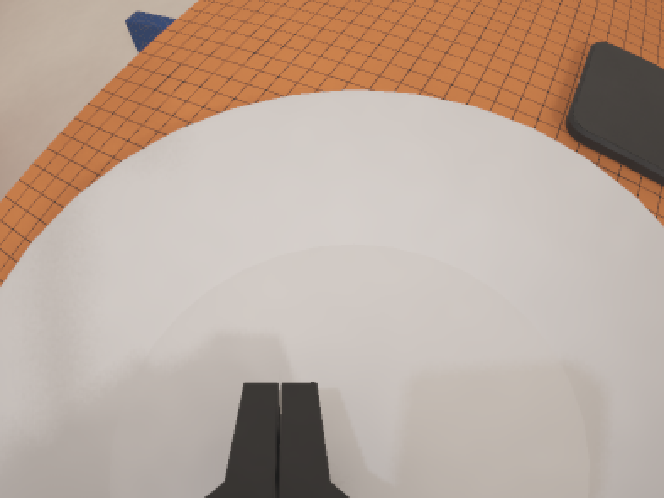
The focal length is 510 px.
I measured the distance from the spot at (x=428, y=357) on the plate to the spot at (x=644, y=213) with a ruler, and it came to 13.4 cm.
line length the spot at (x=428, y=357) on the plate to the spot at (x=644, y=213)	13.4 cm.
